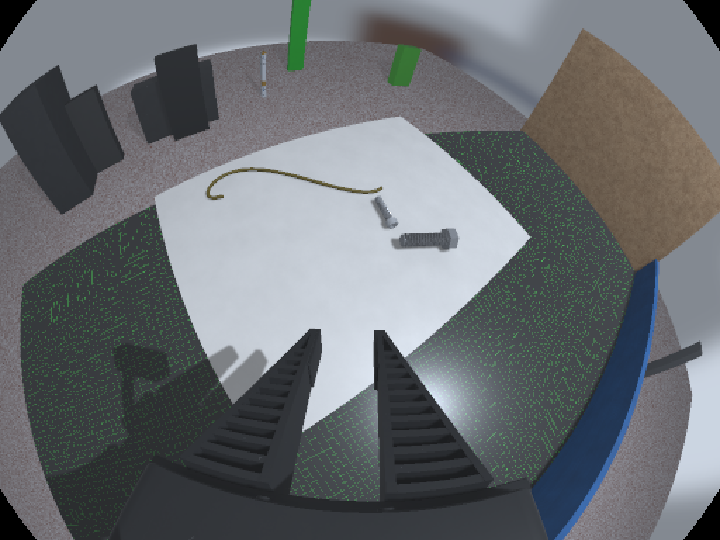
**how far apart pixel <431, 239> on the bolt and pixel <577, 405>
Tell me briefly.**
Around 0.416 m.

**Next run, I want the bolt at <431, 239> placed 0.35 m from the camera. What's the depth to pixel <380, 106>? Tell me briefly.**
About 2.228 m.

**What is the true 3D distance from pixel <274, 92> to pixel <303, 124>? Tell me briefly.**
roughly 0.742 m

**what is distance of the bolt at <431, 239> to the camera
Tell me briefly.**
Somewhere near 0.384 m.

